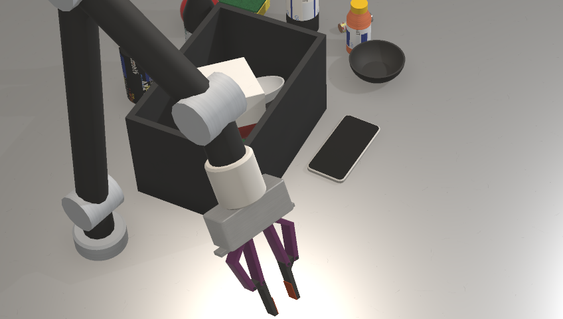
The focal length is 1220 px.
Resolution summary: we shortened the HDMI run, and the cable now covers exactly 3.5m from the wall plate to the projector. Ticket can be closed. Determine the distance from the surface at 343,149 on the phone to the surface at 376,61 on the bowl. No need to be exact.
~0.2m
